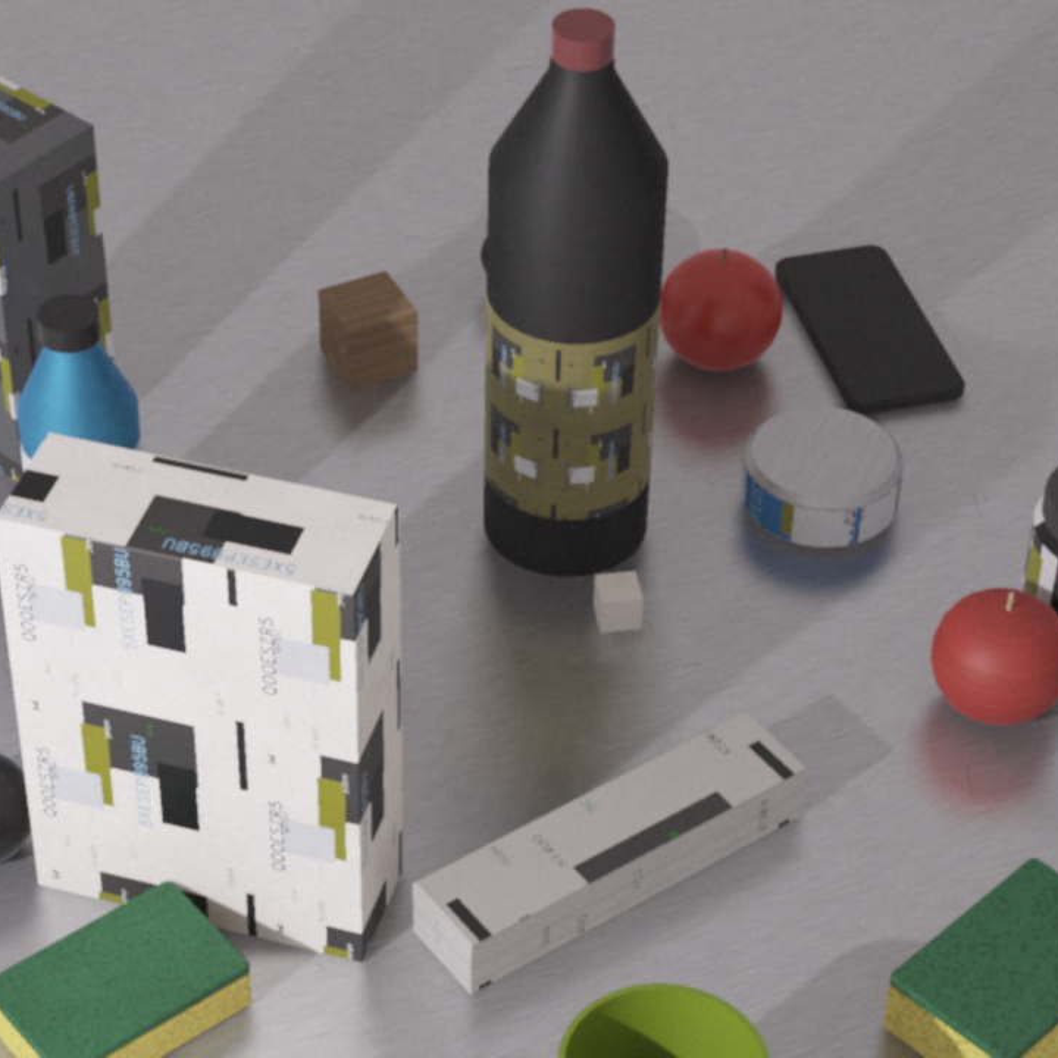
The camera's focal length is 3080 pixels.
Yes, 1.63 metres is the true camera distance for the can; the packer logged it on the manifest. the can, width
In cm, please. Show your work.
Distance from the camera = 163.0 cm (your figure)
Opposite edges: (742, 469), (900, 485)
Apparent size = sqrt((900 - 742)^2 + (485 - 469)^2) = 159 px
True size = distance from the camera * apparent size / focal length = 163.0 * 159 / 3080 = 8.4 cm
